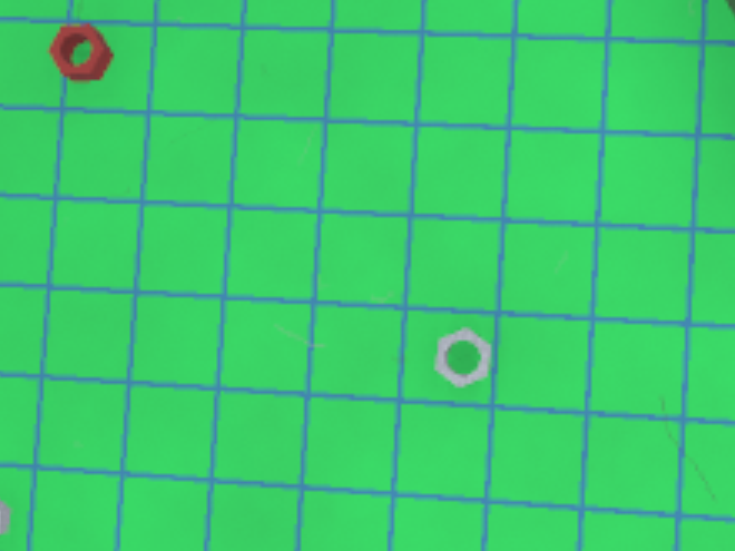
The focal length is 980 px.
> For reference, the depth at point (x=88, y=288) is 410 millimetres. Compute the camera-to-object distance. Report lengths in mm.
410 millimetres
